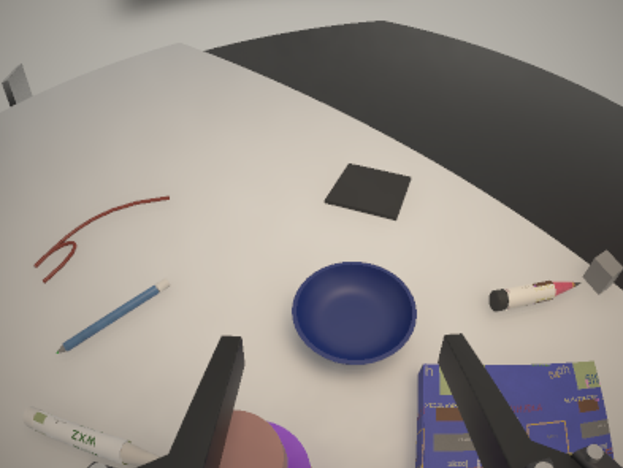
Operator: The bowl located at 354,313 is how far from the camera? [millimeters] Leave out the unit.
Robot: 241
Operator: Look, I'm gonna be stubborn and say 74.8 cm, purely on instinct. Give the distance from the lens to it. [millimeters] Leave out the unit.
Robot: 241
